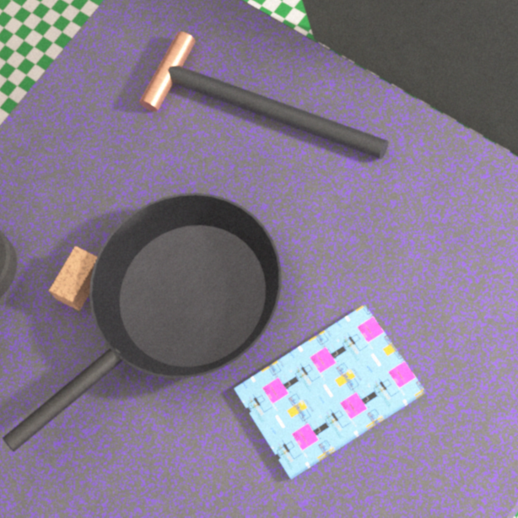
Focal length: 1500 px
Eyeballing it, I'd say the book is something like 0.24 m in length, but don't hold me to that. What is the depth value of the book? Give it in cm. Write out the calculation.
Physical size ≈ 18.5 cm
Edges: (262, 433), (395, 348)
Size in the image = sqrt((395 - 262)^2 + (433 - 348)^2) = 158 px
Depth = focal length * physical size / size in the image = 1500 * 18.5 / 158 = 175.6 cm
